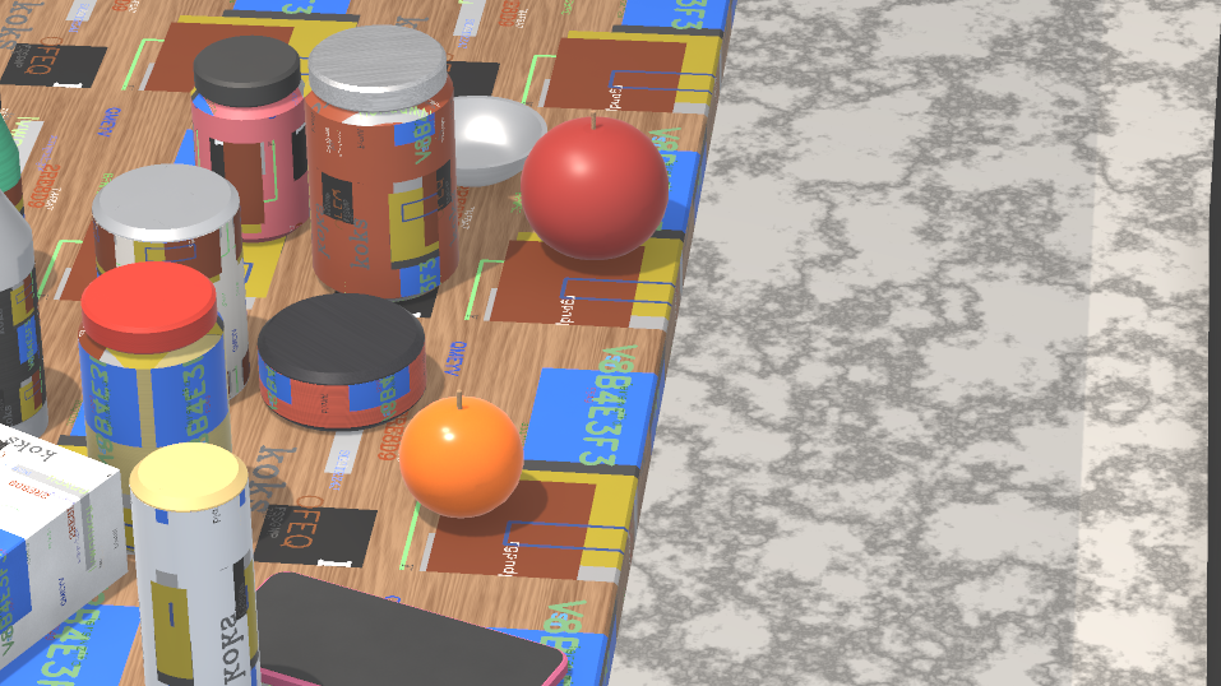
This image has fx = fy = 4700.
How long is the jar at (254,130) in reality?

0.11 m

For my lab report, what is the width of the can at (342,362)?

0.08 m

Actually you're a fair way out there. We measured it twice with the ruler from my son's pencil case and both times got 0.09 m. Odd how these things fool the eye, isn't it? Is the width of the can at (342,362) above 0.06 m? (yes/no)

yes

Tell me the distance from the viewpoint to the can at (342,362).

2.52 m

